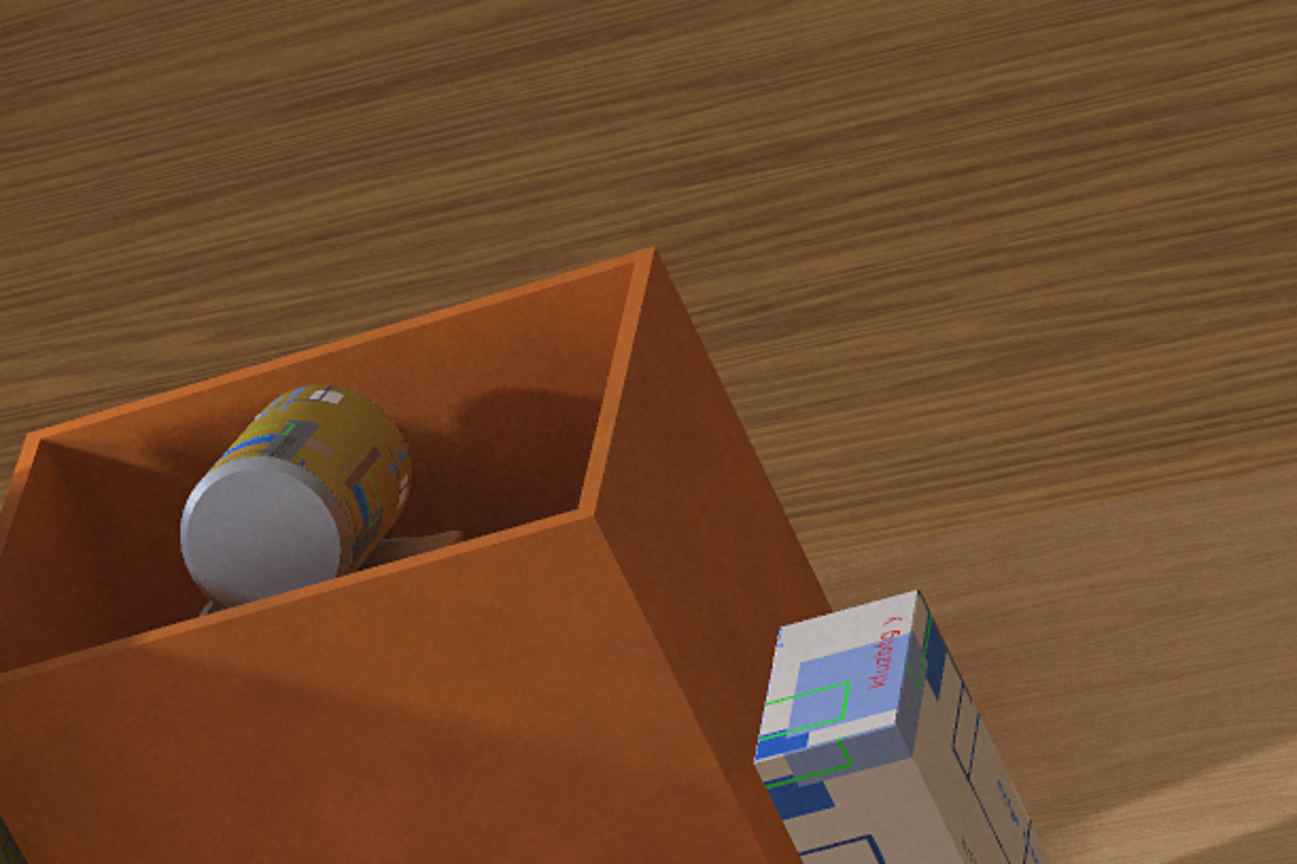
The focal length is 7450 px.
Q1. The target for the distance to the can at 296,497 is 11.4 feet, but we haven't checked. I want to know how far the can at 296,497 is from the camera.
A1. The can at 296,497 sits about 10.1 feet away.

